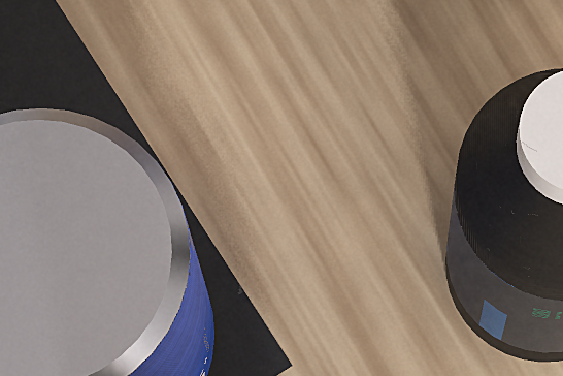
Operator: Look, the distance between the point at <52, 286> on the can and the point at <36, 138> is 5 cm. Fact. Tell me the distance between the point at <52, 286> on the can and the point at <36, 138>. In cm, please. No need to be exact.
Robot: 5 cm.
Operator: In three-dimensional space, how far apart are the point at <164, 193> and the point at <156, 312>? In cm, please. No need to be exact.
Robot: Approximately 4 cm.
